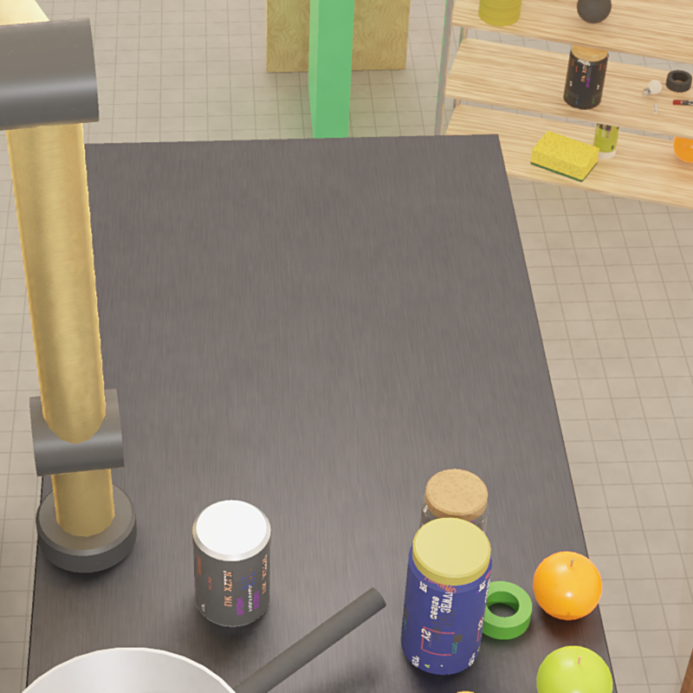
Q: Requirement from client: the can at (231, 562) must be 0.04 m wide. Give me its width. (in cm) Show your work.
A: Distance from the camera ≈ 165.4 cm
Edge pixels: (194, 563), (269, 563)
Span in pixels = 269 − 194 = 75 px
Focal length ≈ 1740 px
Real span = distance from the camera × span in pixels / focal length = 165.4 × 75 / 1740 = 7.1 cm
